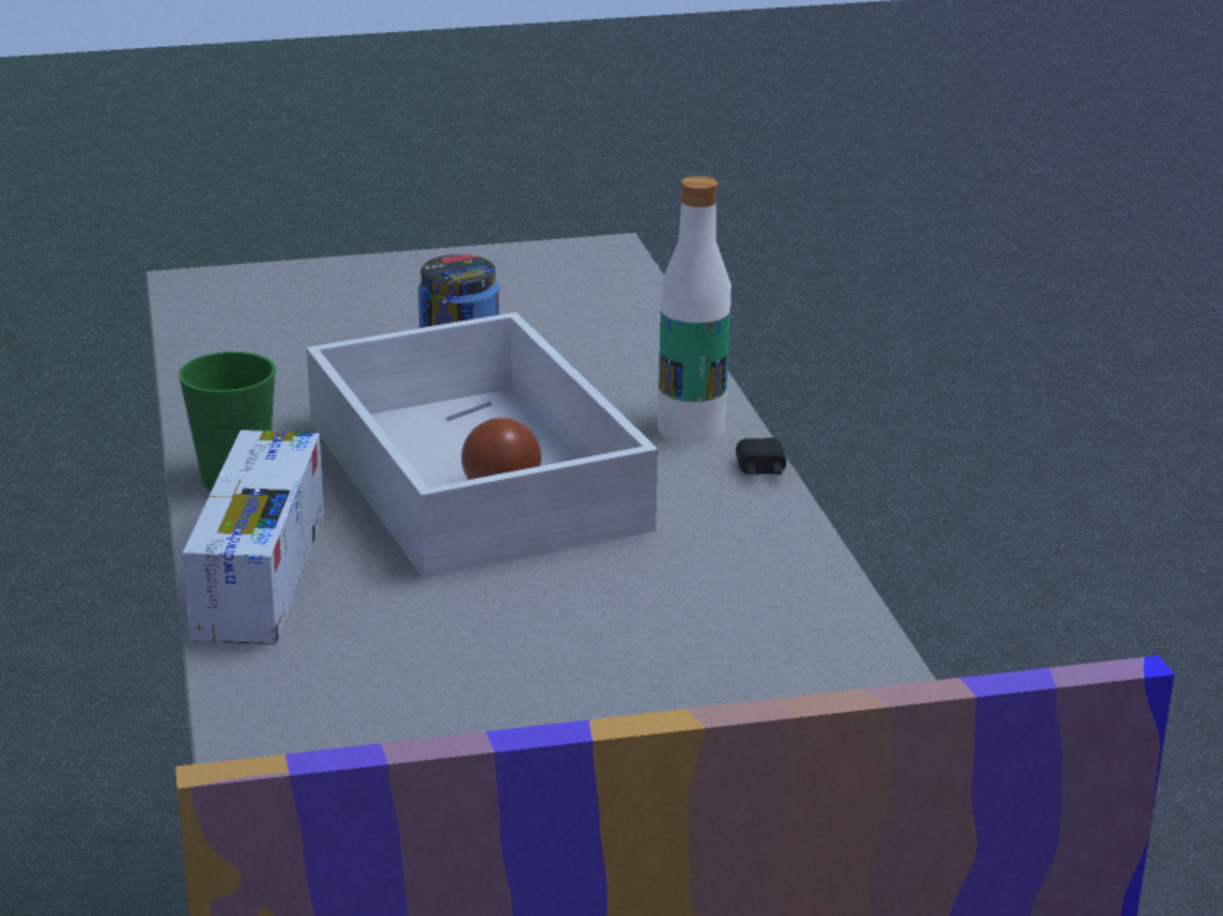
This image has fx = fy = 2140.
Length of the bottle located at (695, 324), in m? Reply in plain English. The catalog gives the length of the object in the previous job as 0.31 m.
Around 0.24 m long.
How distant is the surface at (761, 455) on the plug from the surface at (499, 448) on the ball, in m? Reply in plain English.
Approximately 0.23 m.
